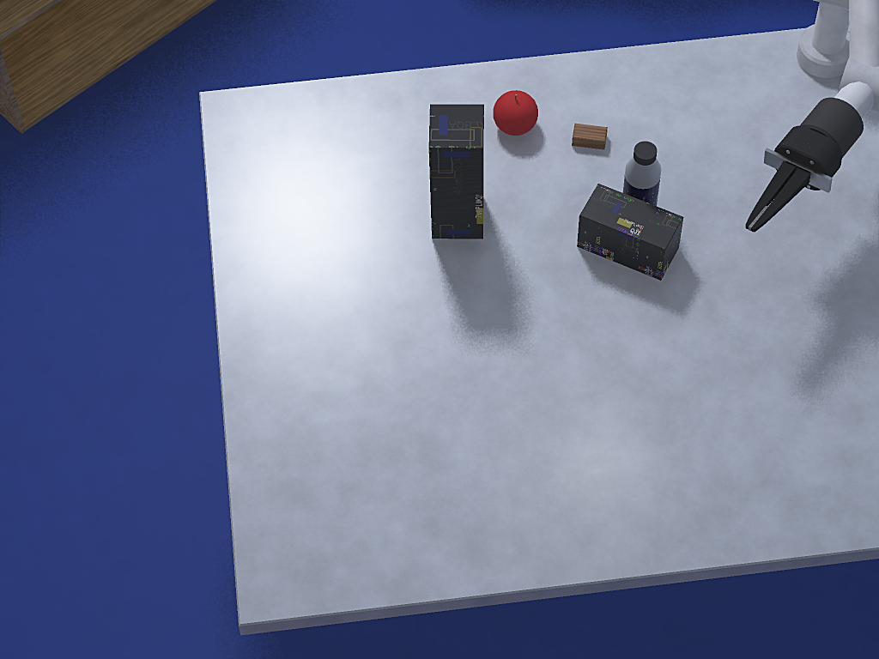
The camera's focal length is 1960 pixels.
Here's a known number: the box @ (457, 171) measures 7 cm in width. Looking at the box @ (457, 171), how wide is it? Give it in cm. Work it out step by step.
Real span ≈ 7.0 cm (as stated)
So the width is 7.0 cm.
